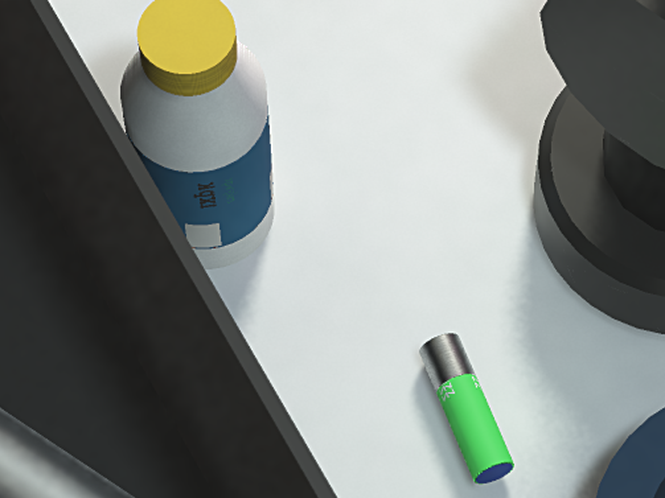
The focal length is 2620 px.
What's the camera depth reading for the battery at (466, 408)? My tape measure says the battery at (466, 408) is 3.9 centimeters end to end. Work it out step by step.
True span = 3.9 cm, as given
Opposite edges: (436, 337), (496, 478)
Span in pixels = √((496 - 436)² + (478 - 337)²) = 153 px
Depth = focal length · true span / span in pixels = 2620 · 3.9 / 153 = 66.8 cm
